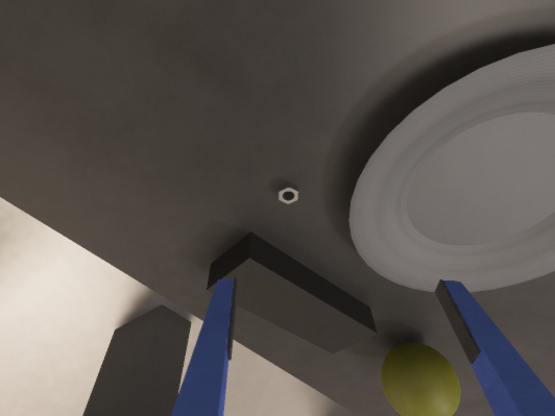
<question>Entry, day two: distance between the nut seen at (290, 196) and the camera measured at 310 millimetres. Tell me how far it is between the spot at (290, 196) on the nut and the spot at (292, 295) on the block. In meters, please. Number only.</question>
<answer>0.114</answer>
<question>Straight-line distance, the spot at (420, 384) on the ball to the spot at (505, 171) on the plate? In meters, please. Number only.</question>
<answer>0.279</answer>
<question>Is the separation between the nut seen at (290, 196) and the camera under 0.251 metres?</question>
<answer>Nope.</answer>
